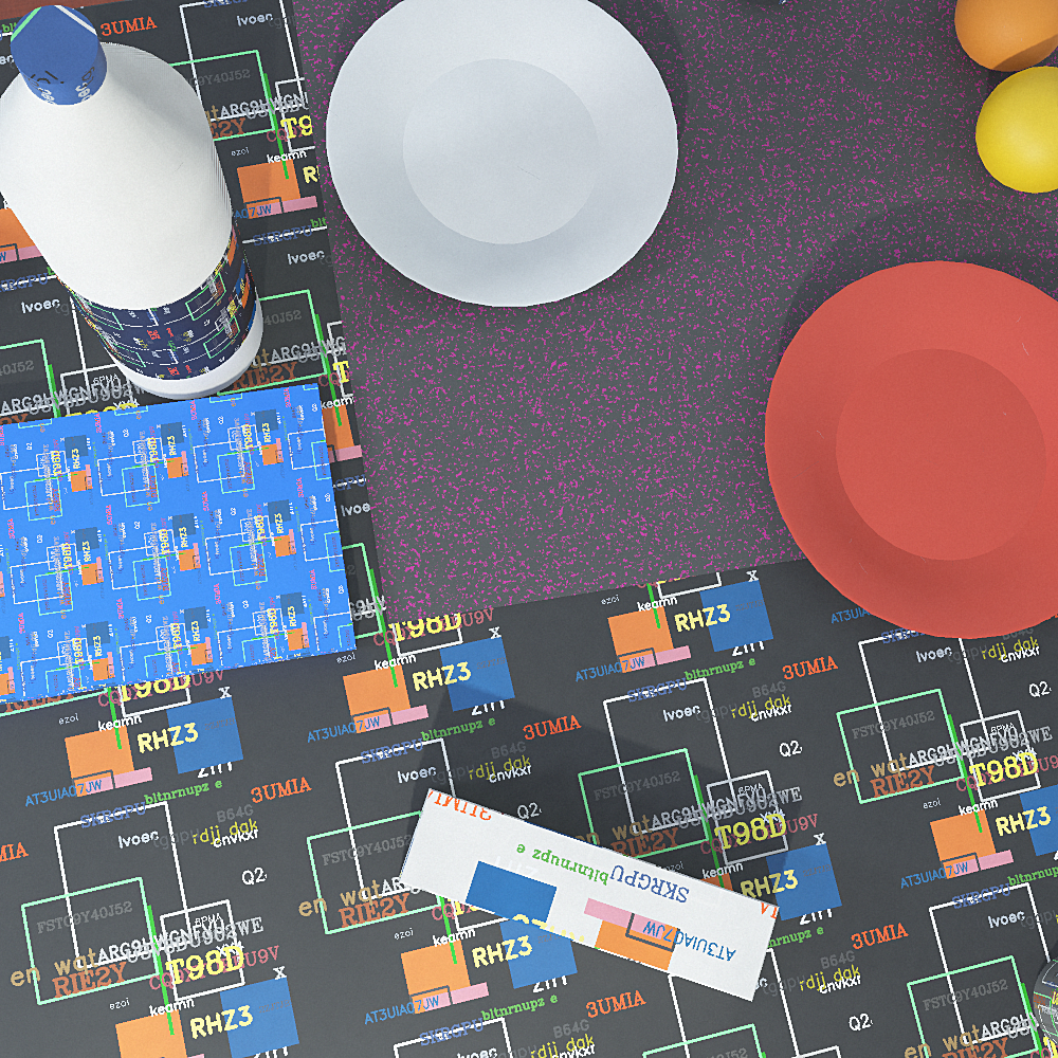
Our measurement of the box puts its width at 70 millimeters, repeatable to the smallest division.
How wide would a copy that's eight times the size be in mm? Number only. 560
